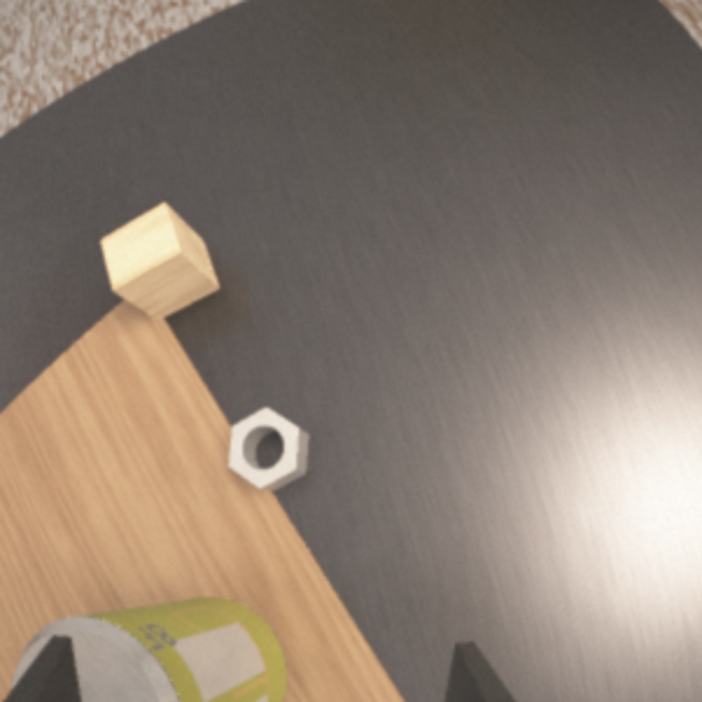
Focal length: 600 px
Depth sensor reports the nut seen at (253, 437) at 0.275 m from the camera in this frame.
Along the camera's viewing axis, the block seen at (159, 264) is 0.273 m out.
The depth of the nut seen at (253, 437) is 0.275 m.
